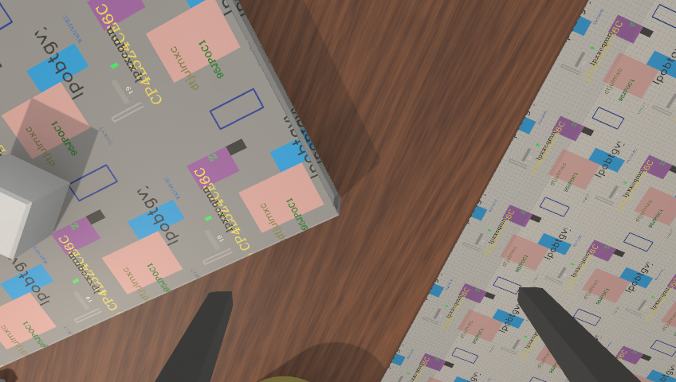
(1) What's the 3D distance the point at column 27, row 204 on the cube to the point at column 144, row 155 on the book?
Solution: The Euclidean distance from the point at column 27, row 204 on the cube to the point at column 144, row 155 on the book measures 44 millimetres.
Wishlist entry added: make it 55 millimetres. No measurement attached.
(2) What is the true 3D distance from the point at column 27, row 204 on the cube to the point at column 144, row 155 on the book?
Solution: The 3D distance between the point at column 27, row 204 on the cube and the point at column 144, row 155 on the book comes to 44 millimetres.
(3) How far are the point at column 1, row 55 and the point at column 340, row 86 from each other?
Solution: The Euclidean distance from the point at column 1, row 55 to the point at column 340, row 86 measures 131 millimetres.
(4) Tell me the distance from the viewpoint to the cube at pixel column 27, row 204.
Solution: Relative to the camera, the cube at pixel column 27, row 204 sits at a depth of 171 millimetres.
